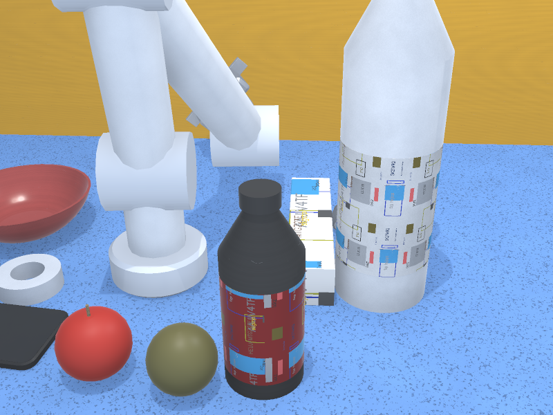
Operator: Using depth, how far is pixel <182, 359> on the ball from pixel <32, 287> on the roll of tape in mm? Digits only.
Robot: 208
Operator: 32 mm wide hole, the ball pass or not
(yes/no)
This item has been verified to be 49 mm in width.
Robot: no
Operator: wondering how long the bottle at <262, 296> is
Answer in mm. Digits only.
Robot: 159
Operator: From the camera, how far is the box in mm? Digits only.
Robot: 565
